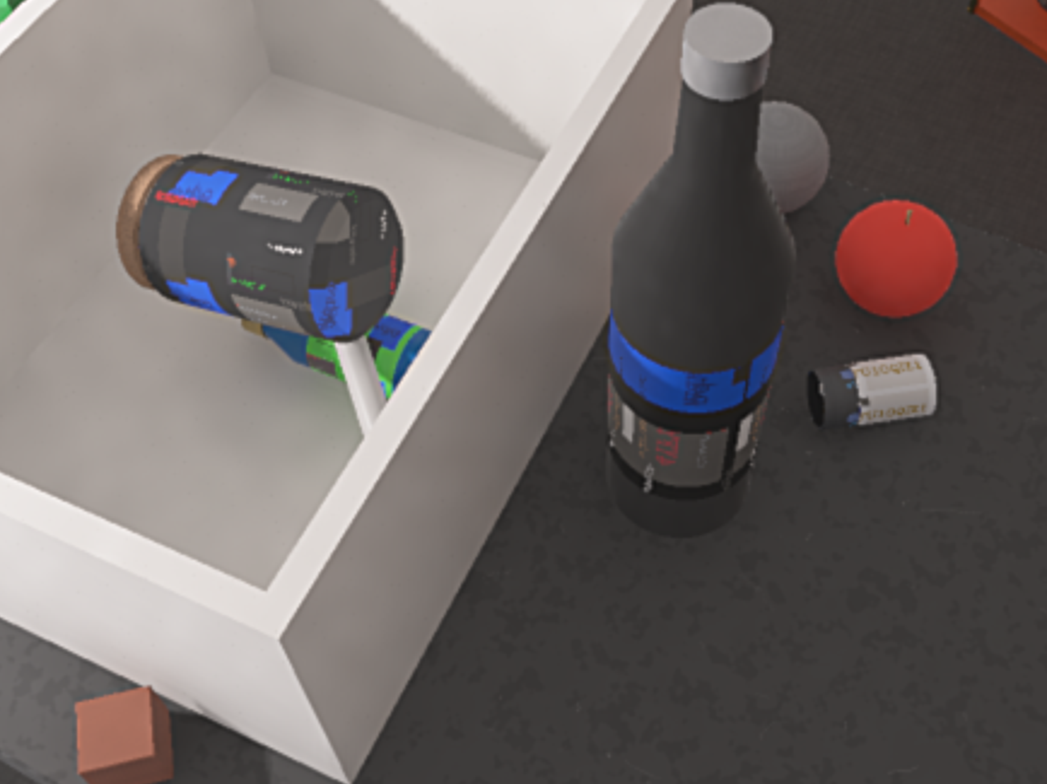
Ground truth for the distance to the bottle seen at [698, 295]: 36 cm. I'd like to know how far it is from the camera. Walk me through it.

Distance from the camera ≈ 36.0 cm (from the question)
No estimate is needed, so the answer is 36.0 cm.
